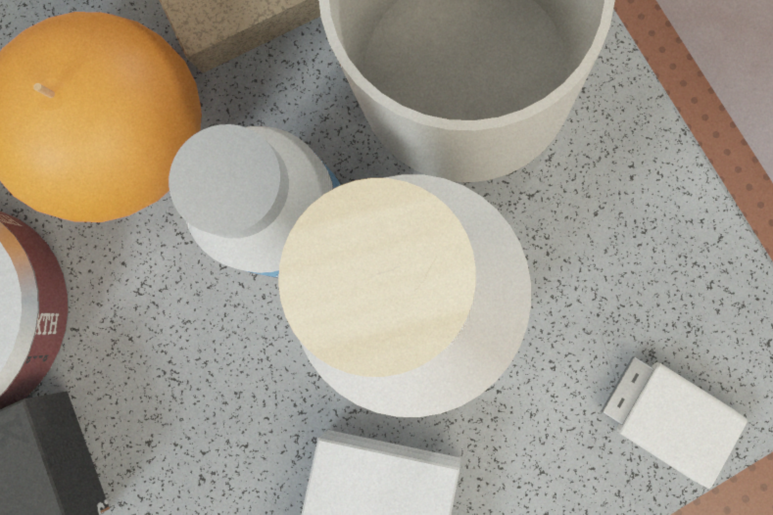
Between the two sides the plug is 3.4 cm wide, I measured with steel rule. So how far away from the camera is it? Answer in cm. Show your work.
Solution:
Actual span = 3.4 cm, as given
Edge pixels: (651, 453), (694, 385)
Apparent span = sqrt((694 - 651)**2 + (453 - 385)**2) = 80 px
Focal length ~ 930 px
Distance from the camera = focal length * actual span / apparent span = 930 * 3.4 / 80 = 39.5 cm
